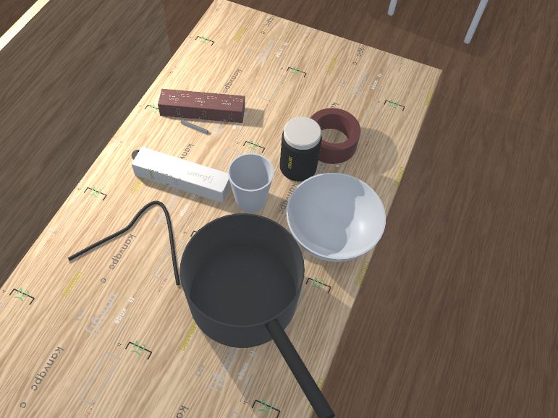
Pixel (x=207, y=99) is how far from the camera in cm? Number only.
118.4

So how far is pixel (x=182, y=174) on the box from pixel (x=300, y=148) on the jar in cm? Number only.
23.5

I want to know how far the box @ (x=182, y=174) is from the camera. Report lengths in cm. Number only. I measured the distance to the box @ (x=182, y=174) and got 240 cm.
240

